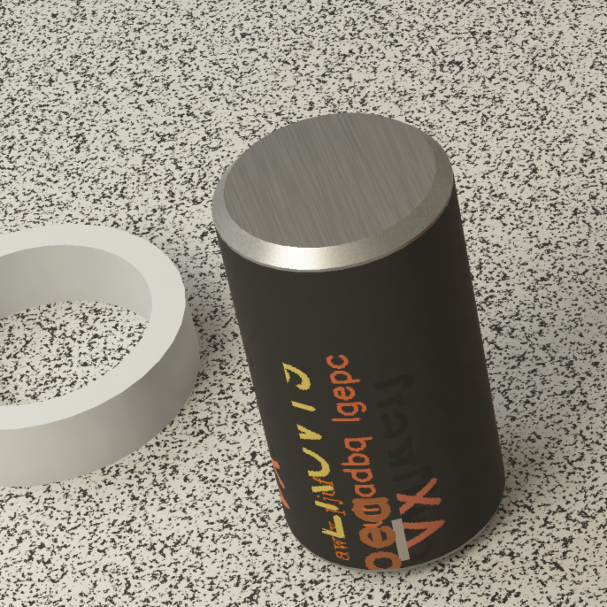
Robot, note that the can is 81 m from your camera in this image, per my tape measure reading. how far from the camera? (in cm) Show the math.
81 m can't be right, so I'll go by the picture.
Actual span ≈ 13.3 cm
Endpoints: (314, 116), (420, 565)
Apparent span = √((420 − 314)² + (565 − 116)²) = 461 px
Focal length ≈ 2880 px
Distance from the camera = focal length × actual span / apparent span = 2880 × 13.3 / 461 = 83.1 cm
